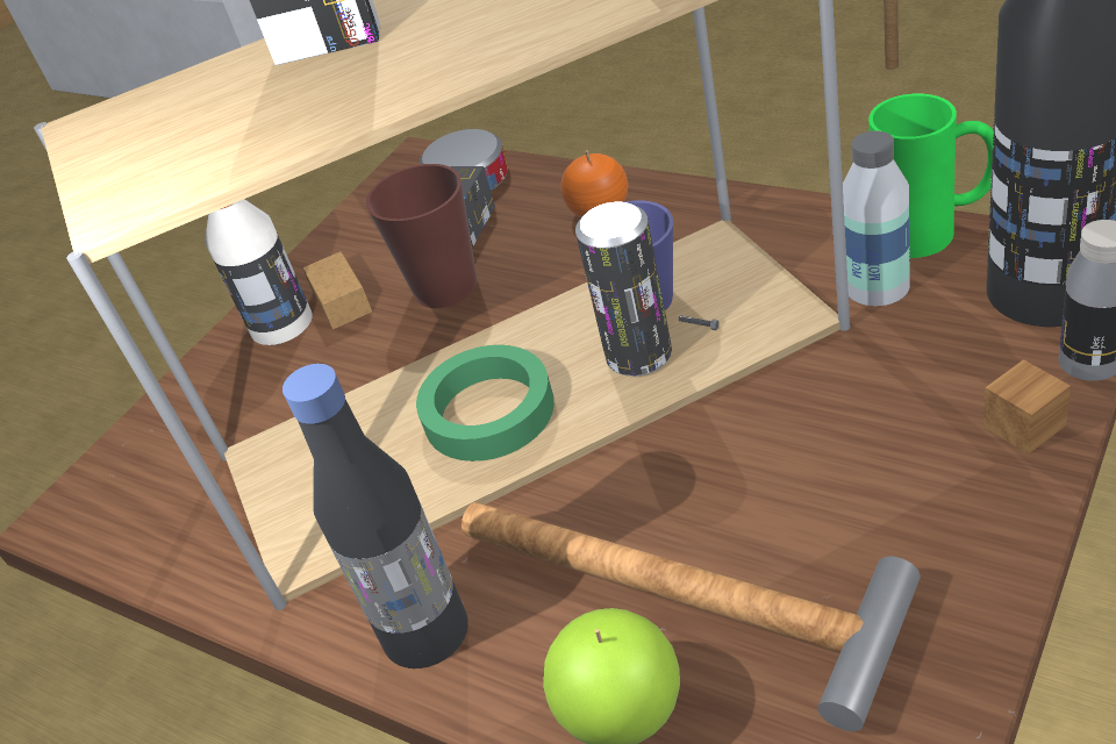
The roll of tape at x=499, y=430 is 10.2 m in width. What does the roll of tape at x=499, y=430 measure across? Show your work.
10.2 m can't be right, so I'll go by the picture.
Depth ~ 91.0 cm
Edges: (423, 428), (548, 377)
Span in the image = sqrt((548 - 423)**2 + (428 - 377)**2) = 135 px
Focal length ~ 1200 px
Actual span = depth * span in the image / focal length = 91.0 * 135 / 1200 = 10.2 cm
